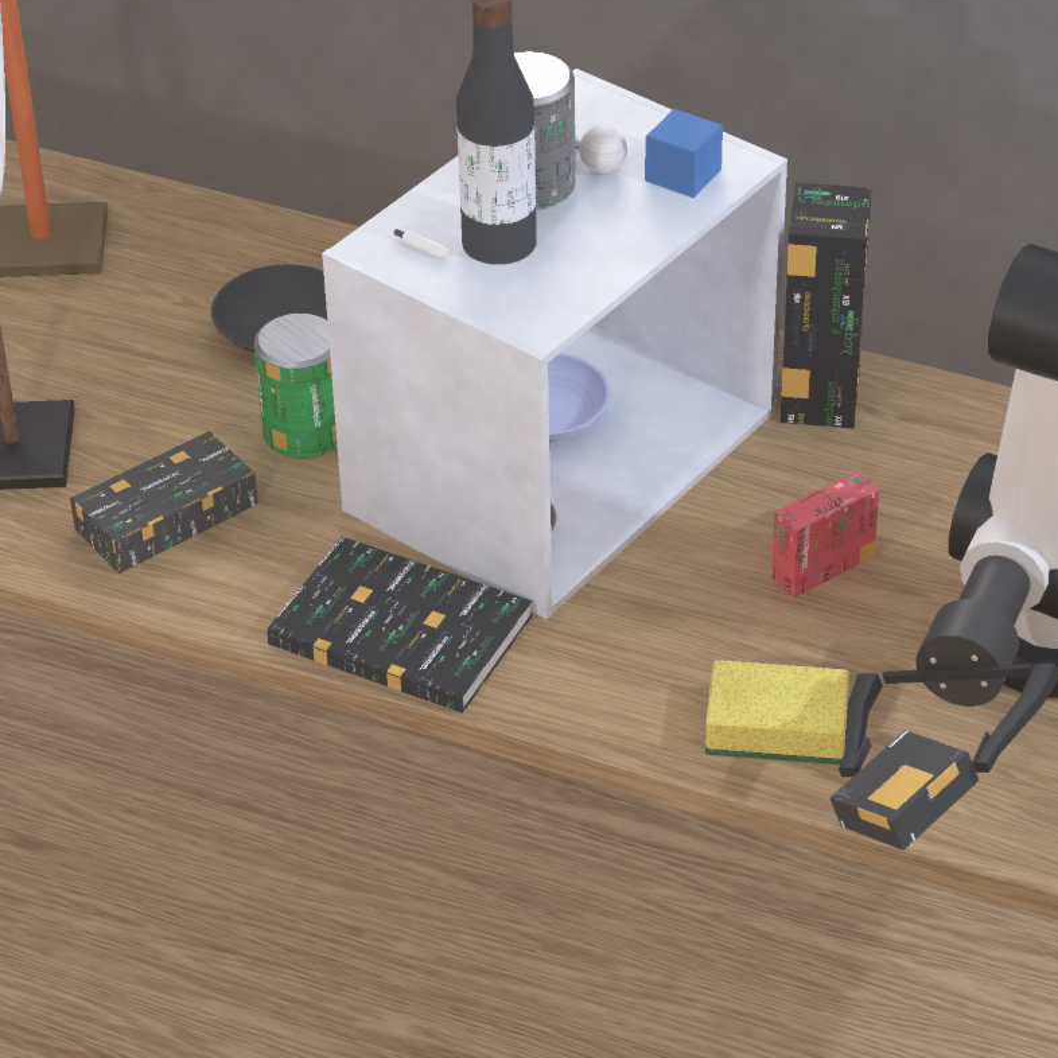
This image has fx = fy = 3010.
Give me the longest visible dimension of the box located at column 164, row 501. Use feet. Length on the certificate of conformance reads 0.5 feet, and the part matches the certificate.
0.5 feet
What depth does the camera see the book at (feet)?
roughly 8.4 feet
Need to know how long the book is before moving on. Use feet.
roughly 0.6 feet
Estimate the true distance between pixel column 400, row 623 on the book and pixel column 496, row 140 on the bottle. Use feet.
roughly 1.4 feet
